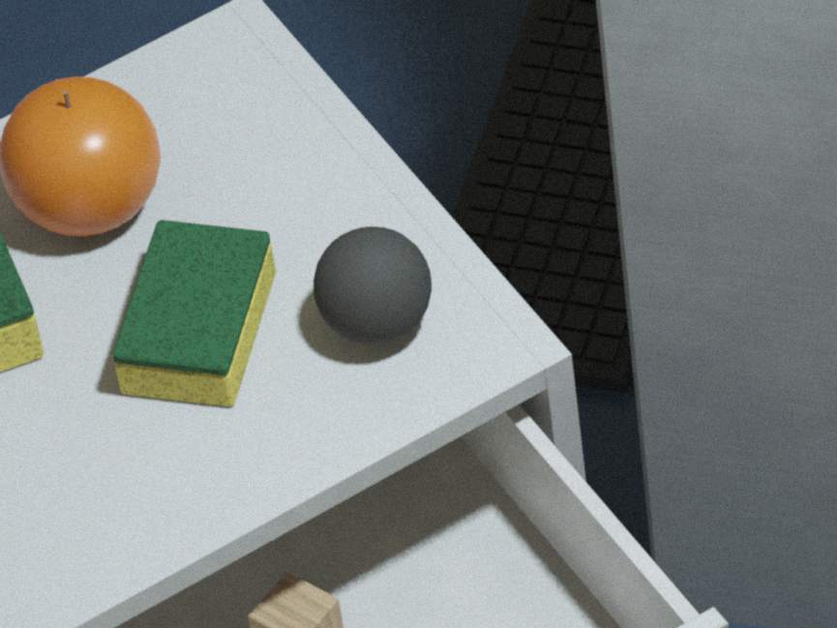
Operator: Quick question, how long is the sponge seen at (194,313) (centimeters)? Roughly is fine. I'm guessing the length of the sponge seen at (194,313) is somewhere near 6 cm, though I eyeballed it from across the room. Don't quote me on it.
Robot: 9
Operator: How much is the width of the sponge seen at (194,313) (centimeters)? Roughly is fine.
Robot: 6
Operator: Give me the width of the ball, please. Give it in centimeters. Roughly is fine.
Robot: 6
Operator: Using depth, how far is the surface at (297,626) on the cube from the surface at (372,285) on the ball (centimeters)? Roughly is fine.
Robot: 17
